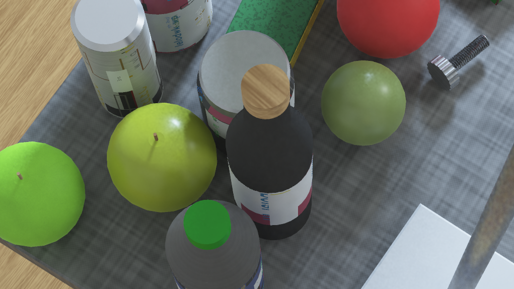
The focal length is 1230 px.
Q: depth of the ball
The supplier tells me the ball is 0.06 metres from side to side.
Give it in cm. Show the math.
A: Real size: about 6.0 cm (from the question)
Edges: (321, 98), (404, 107)
Size in the image = sqrt((404 - 321)^2 + (107 - 98)^2) = 83 px
Depth = focal length * real size / size in the image = 1230 * 6.0 / 83 = 88.9 cm
